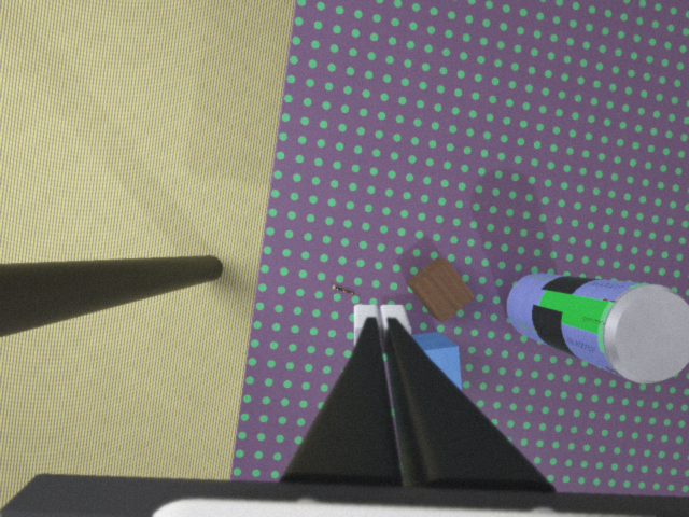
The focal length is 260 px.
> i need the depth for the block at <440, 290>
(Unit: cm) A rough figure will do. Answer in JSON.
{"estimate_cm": 26}
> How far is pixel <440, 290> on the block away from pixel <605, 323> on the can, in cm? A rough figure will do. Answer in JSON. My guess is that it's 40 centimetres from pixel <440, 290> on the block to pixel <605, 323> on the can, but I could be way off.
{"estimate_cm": 12}
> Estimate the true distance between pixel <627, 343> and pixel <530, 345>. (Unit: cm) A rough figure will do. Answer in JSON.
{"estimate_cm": 12}
